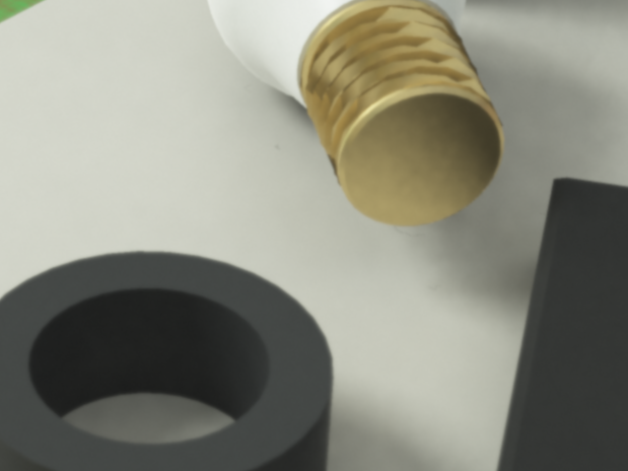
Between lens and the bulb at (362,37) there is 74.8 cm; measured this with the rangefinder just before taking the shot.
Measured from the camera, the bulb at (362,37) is 74.8 cm away.
